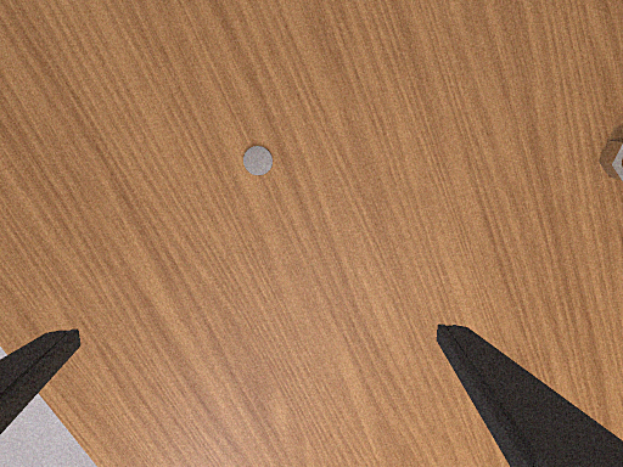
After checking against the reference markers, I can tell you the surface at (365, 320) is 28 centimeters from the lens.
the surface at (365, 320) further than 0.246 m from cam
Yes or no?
Yes

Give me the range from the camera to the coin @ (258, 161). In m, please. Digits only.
0.242

